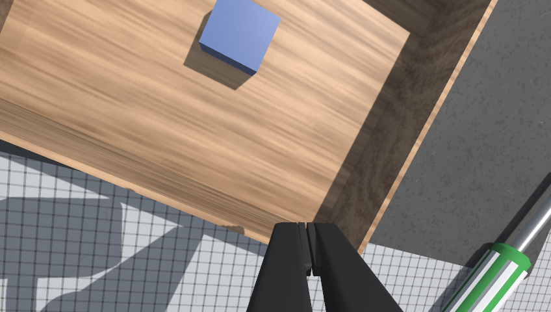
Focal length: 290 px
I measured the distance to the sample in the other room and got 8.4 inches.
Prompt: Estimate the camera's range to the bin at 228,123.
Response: 7.3 inches

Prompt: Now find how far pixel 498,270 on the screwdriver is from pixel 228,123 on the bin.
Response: 9.2 inches

